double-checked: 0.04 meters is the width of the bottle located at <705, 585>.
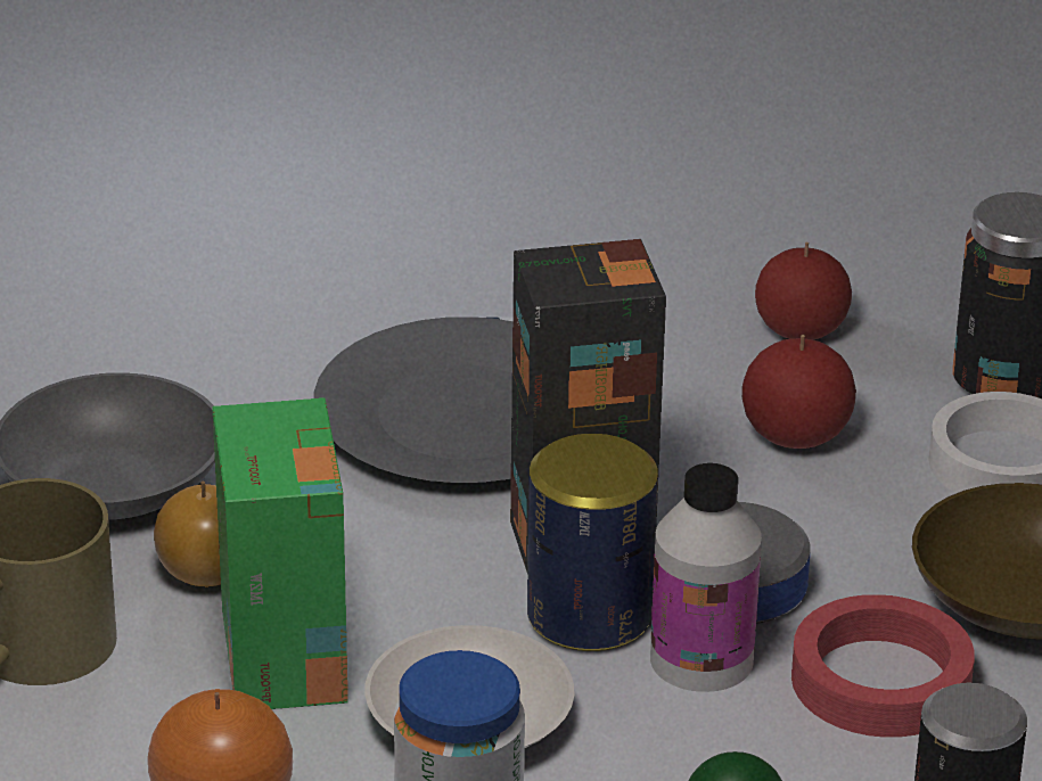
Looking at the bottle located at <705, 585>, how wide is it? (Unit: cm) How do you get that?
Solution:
Real size: about 4.0 cm (as stated)
Answer: 4.0 cm
